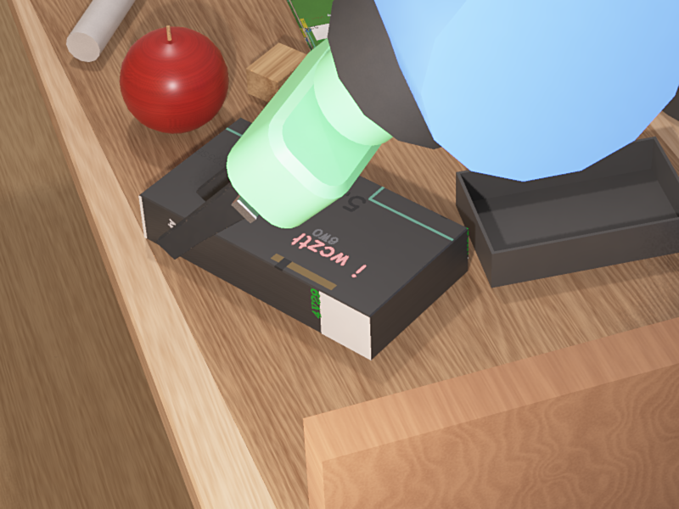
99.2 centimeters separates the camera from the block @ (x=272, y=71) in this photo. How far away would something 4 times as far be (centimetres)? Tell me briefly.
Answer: That would be 396.8 cm.
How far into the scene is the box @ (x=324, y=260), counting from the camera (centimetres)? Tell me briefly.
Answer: It's 87.1 cm away.
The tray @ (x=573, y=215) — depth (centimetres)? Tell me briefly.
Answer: The depth is 92.4 cm.
